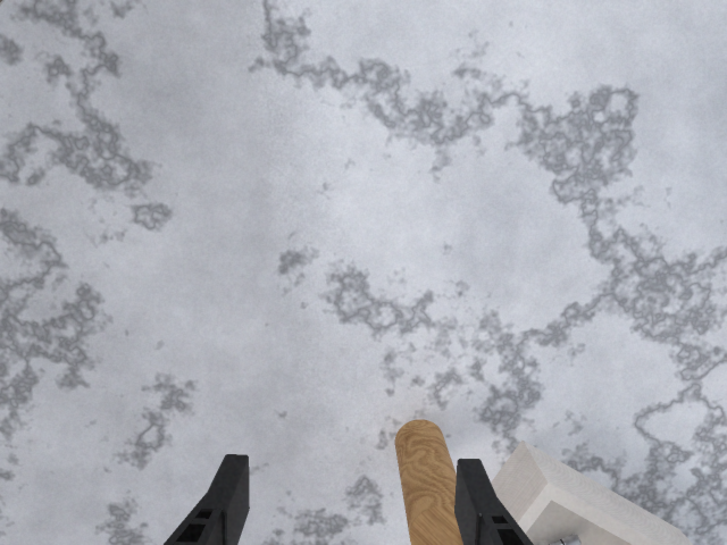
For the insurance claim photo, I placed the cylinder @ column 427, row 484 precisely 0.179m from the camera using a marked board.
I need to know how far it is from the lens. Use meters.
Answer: 0.179m.
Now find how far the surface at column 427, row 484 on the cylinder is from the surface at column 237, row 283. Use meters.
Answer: Around 0.102m.
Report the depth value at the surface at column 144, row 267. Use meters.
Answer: Around 0.204m.
